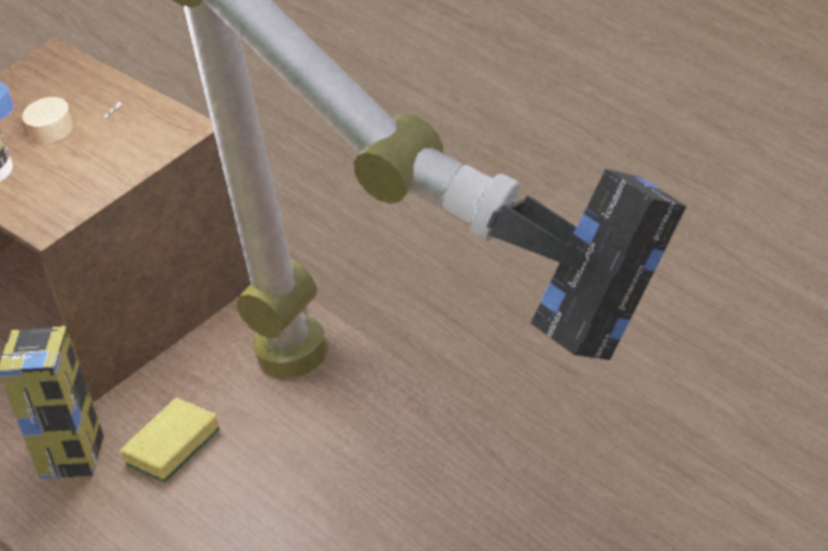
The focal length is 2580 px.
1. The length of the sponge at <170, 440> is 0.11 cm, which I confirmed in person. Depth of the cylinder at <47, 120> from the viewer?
Roughly 3.34 metres
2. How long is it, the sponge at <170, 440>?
It looks closer to 0.11 metres, so I'd double-check that 0.11 cm.
